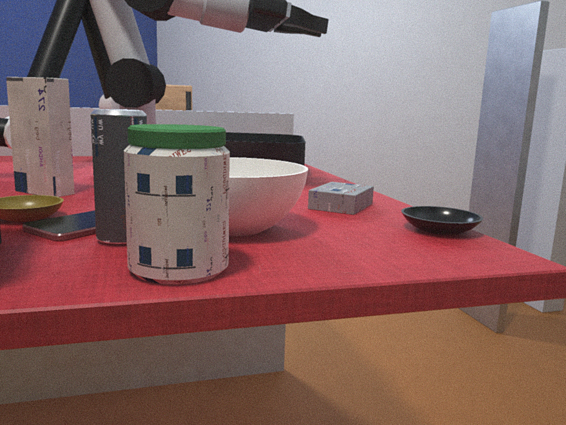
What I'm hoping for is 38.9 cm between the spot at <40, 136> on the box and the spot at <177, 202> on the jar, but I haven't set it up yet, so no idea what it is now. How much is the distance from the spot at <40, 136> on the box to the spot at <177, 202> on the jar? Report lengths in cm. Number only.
43.4
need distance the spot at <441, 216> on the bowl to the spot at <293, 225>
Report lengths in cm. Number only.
19.5
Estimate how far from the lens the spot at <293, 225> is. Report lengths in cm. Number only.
62.4
